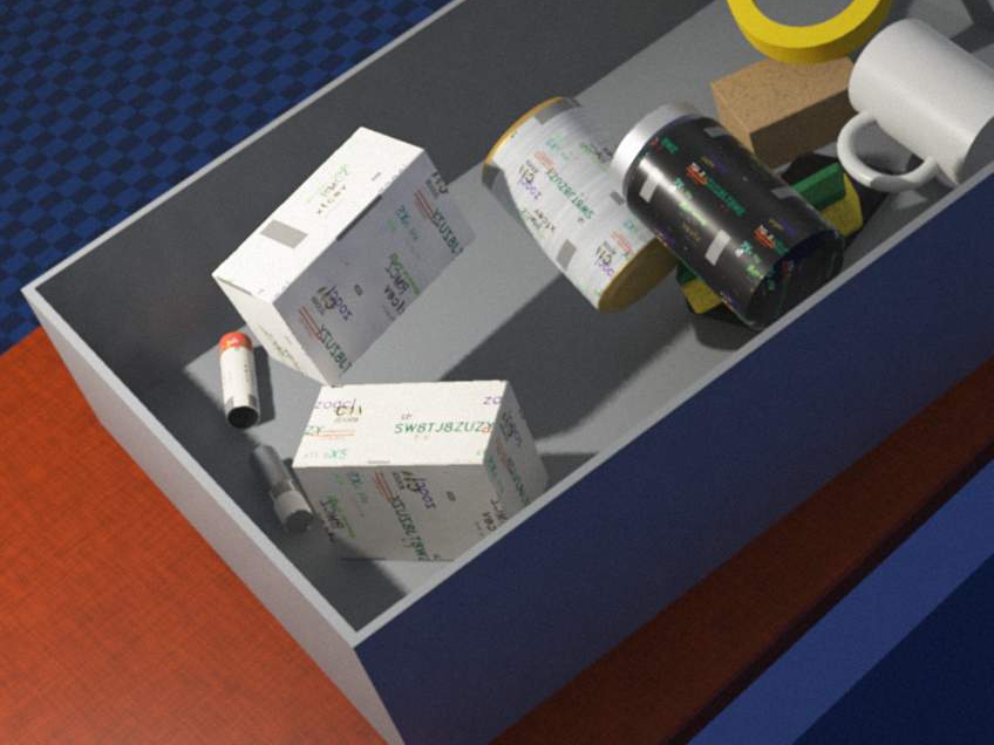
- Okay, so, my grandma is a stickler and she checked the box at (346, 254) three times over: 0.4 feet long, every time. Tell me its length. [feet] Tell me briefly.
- It's 0.4 feet long.
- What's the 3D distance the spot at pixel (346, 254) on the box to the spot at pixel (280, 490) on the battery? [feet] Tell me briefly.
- It comes to 0.4 feet.
